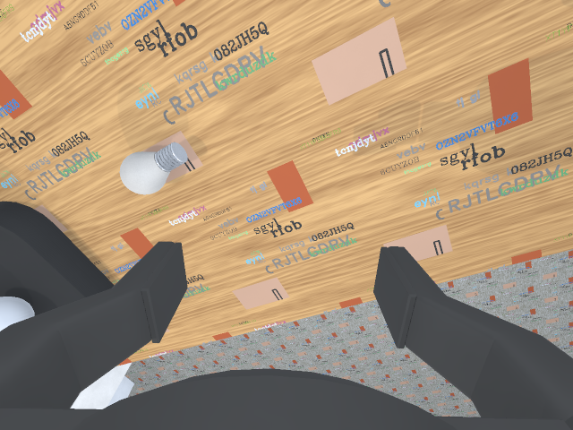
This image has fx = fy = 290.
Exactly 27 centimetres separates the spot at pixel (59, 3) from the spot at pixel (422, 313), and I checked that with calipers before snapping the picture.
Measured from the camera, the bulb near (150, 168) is 21.4 centimetres away.
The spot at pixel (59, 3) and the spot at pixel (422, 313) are 27 centimetres apart.
